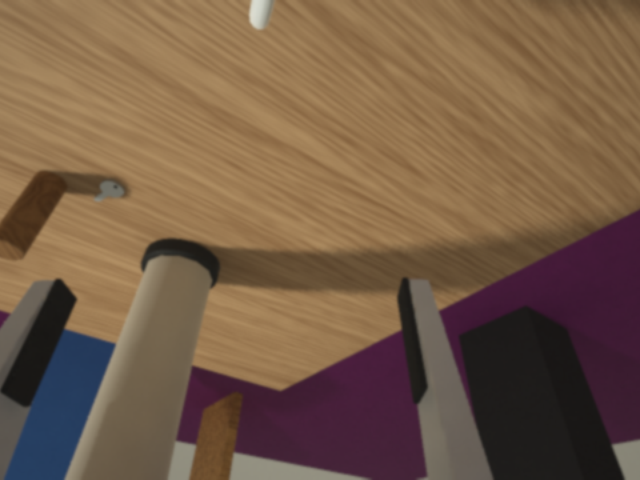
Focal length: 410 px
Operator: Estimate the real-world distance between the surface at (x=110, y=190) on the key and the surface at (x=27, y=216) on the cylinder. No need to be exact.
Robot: around 7 cm
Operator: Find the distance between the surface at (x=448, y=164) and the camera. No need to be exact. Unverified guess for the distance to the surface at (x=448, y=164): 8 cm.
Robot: around 37 cm
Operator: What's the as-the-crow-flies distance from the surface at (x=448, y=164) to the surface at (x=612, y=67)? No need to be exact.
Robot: around 13 cm
